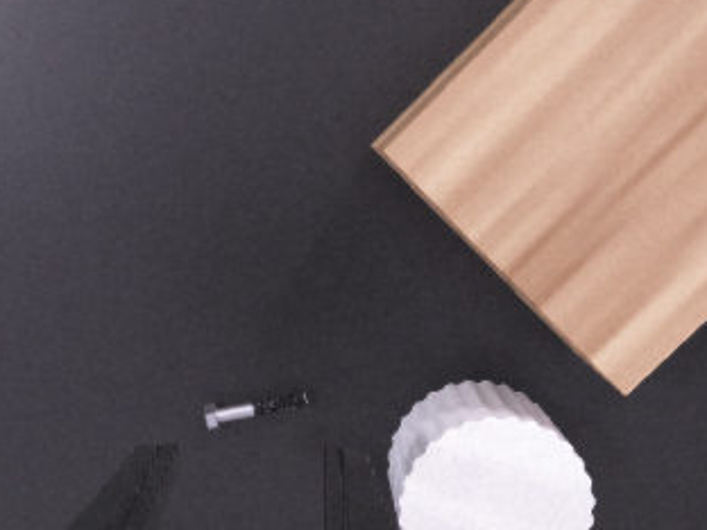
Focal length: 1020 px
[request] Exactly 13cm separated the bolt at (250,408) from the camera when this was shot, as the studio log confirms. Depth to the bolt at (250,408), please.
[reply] 13cm.
